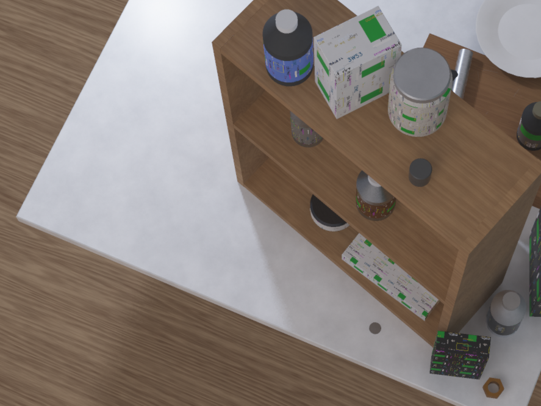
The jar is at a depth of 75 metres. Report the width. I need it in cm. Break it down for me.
75 metres can't be right, so I'll go by the picture.
Distance from the camera ≈ 206.3 cm
Opposite edges: (390, 89), (449, 94)
Size in pixels = √((449 − 390)² + (94 − 89)²) = 59 px
Focal length ≈ 1520 px
Real size = distance from the camera × size in pixels / focal length = 206.3 × 59 / 1520 = 8.0 cm
